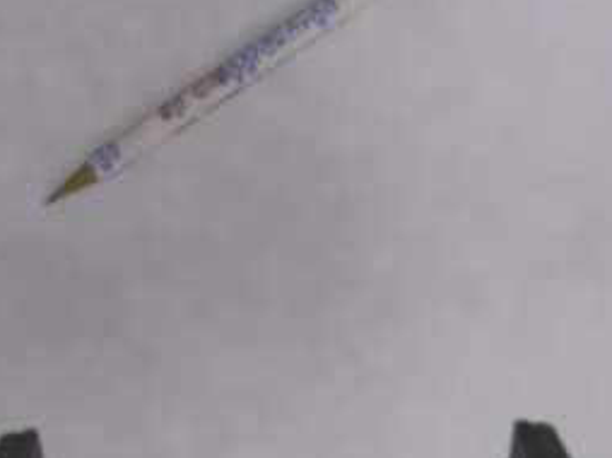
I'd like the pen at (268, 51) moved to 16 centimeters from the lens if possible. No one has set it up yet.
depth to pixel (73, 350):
23 centimeters
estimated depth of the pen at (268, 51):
19 centimeters
